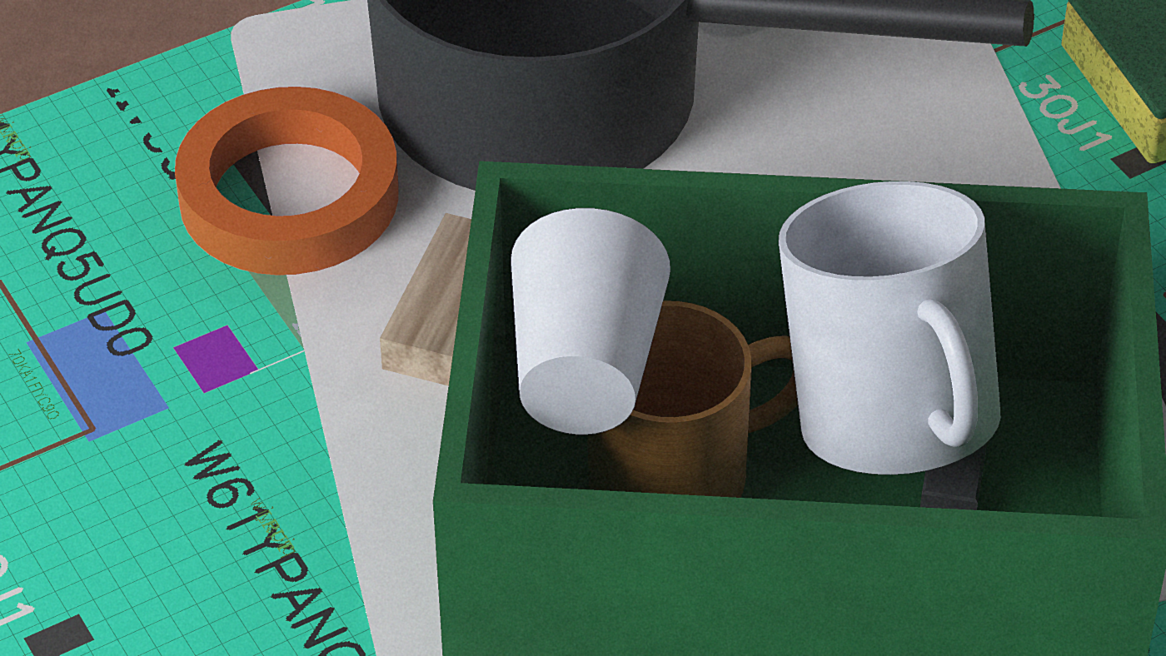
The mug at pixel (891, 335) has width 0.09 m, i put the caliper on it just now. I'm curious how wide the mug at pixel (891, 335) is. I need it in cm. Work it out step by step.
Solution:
Physical size = 9.0 cm (from the question)
No estimate is needed, so the answer is 9.0 cm.
